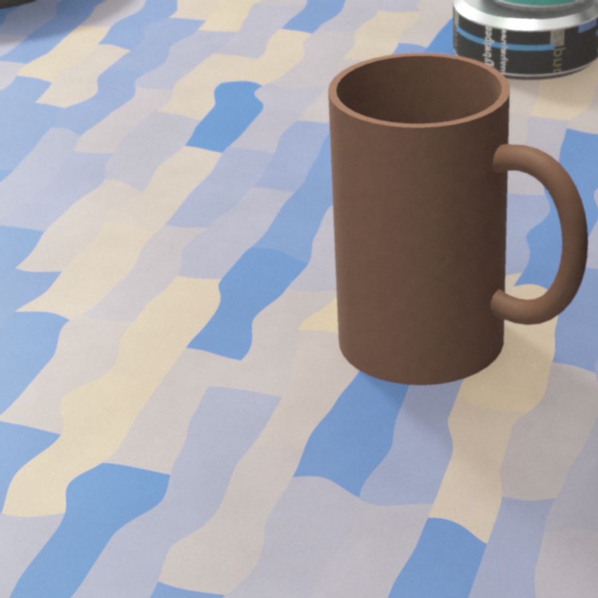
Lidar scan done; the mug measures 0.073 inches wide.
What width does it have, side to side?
About 3.8 inches, going by the photo. Is 0.073 inches a typo?

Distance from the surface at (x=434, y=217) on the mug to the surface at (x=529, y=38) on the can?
11.7 inches

